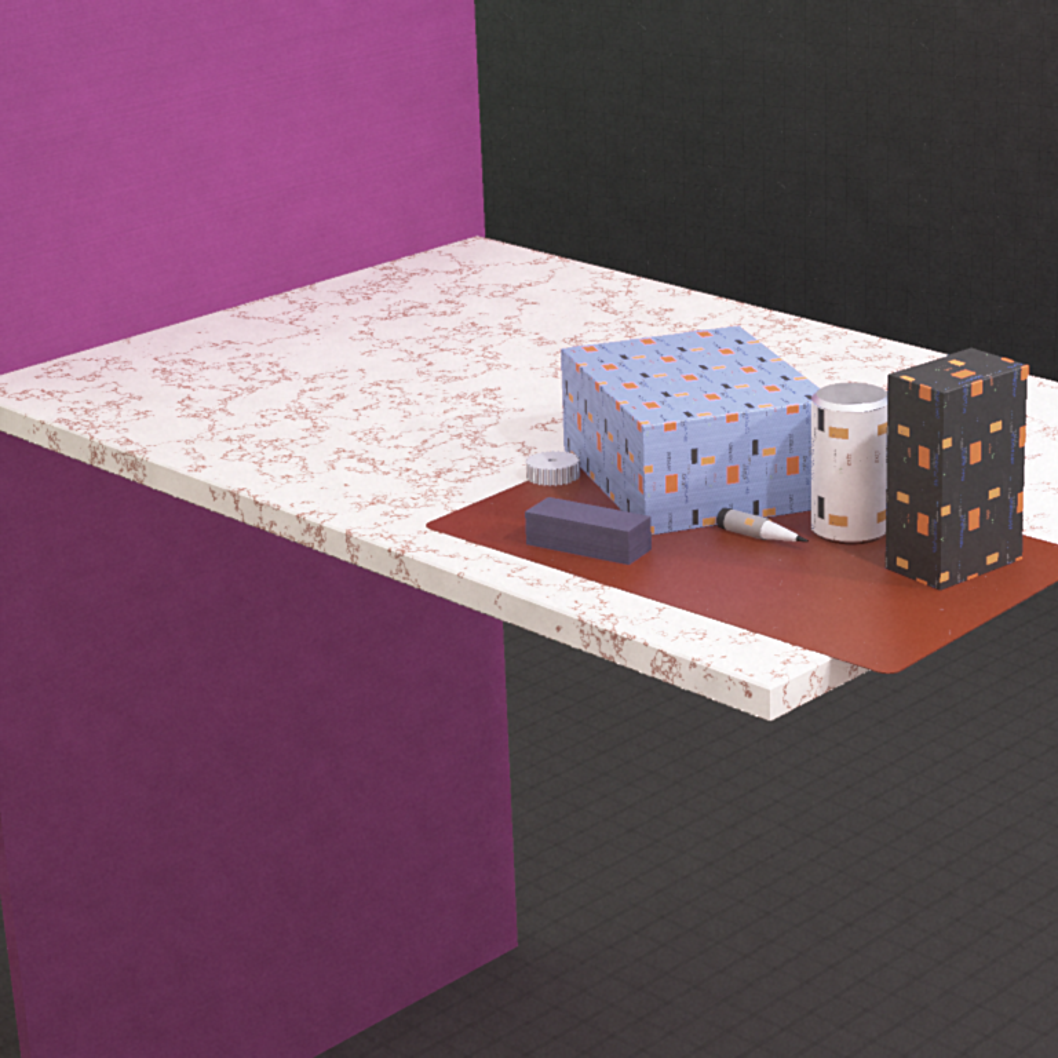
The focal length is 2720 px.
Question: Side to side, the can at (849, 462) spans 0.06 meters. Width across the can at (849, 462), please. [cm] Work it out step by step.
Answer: Real span: about 6.0 cm (your figure)
Answer: 6.0 cm
